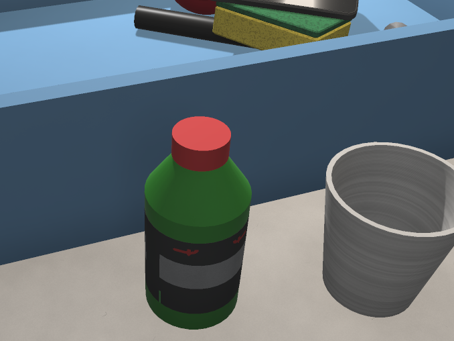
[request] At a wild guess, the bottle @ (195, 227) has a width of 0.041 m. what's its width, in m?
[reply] 0.056 m.
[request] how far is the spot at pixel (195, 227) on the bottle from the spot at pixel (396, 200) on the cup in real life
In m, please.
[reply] 0.153 m.
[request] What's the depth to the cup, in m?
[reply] 0.385 m.
